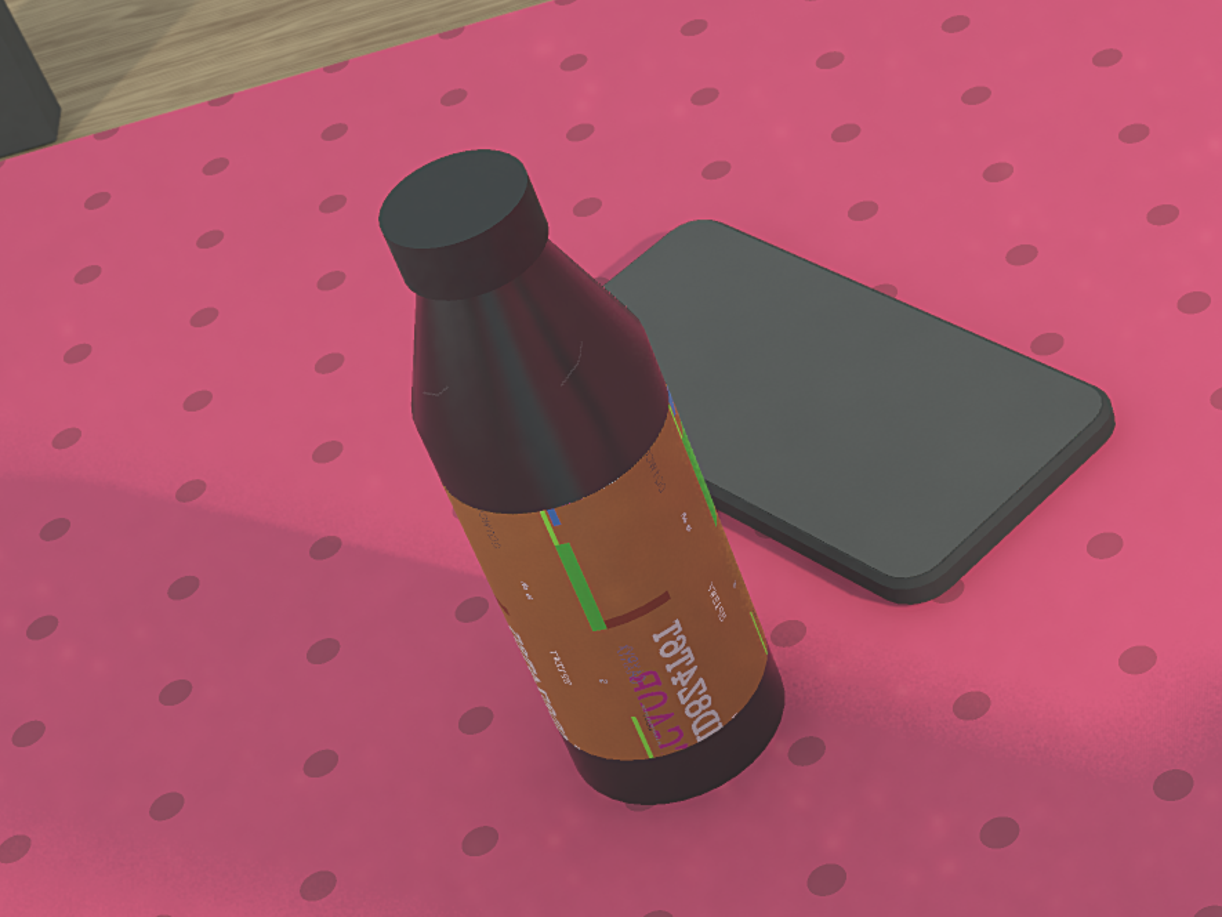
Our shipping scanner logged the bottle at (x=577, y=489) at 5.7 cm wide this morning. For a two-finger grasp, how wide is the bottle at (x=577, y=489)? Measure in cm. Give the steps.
Real span ~ 5.7 cm (as stated)
There's nothing to calculate: the width is 5.7 cm.
